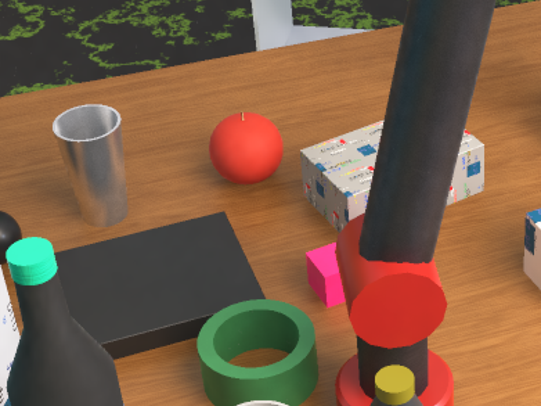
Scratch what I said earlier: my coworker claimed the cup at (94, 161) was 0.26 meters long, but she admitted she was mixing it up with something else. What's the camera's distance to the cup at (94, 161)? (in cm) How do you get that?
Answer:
Real span ≈ 12.6 cm
Edge pixels: (80, 105), (119, 222)
Apparent span = sqrt((119 - 80)^2 + (222 - 105)^2) = 123 px
Focal length ≈ 1360 px
Distance from the camera = focal length * real span / apparent span = 1360 * 12.6 / 123 = 139.3 cm
